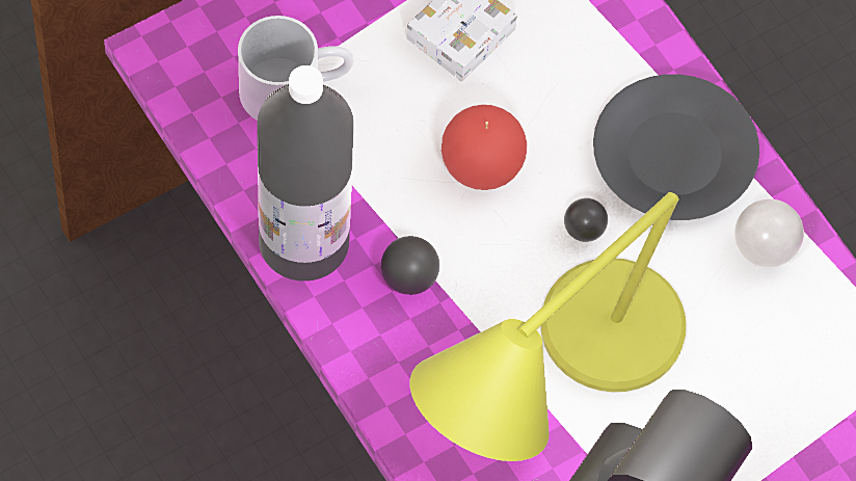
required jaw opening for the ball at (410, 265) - 0.05 meters
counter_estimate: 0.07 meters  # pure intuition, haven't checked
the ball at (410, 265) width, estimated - 0.05 meters
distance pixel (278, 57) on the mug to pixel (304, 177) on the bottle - 0.32 meters
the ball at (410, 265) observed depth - 3.15 meters
